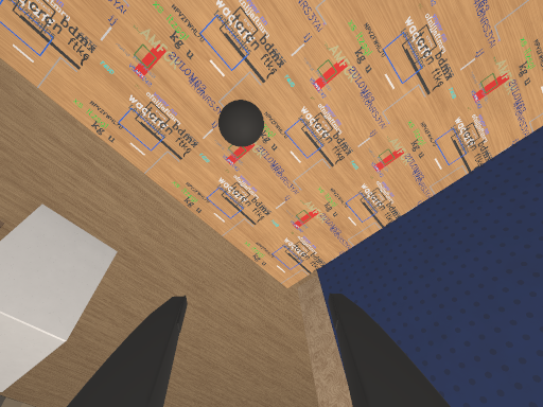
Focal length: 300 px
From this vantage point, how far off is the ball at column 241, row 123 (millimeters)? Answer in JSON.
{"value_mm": 372}
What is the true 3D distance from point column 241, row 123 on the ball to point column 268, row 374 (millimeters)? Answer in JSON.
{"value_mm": 2479}
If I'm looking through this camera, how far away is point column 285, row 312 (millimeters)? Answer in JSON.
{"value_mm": 1983}
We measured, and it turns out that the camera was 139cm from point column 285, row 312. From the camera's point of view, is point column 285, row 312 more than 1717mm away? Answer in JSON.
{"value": false}
